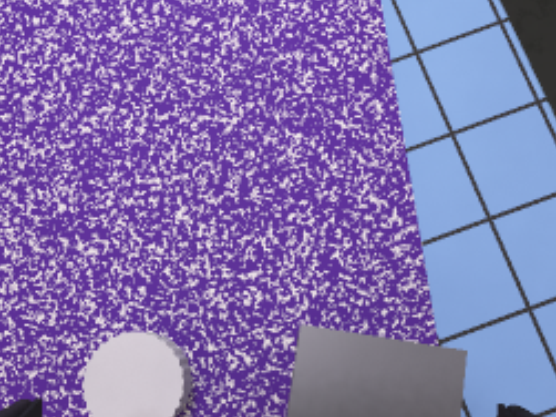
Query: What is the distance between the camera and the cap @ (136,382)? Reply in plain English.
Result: About 0.26 m.
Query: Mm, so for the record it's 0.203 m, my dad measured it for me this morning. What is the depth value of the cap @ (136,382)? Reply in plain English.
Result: It's 0.203 m away.
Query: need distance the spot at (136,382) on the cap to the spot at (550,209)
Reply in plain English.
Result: It comes to 0.144 m.
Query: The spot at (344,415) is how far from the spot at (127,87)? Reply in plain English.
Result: I get 0.134 m.
